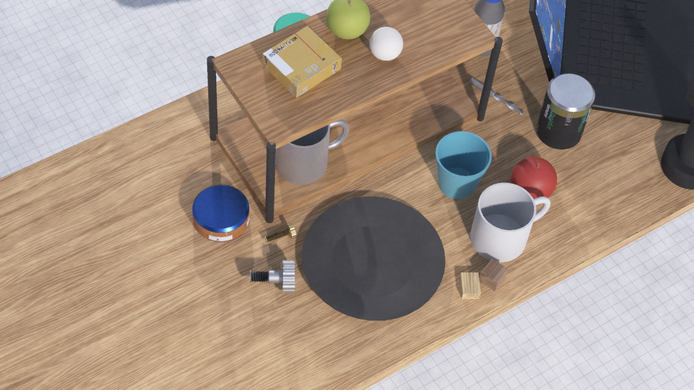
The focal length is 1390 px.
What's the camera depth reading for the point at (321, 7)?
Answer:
3.3 m
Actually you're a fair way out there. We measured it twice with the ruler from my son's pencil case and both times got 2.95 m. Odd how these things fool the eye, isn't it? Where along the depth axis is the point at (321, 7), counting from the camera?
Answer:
2.95 m
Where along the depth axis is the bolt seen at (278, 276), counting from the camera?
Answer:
1.81 m
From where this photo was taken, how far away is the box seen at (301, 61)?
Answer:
1.78 m
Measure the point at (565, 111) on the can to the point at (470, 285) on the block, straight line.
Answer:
0.28 m
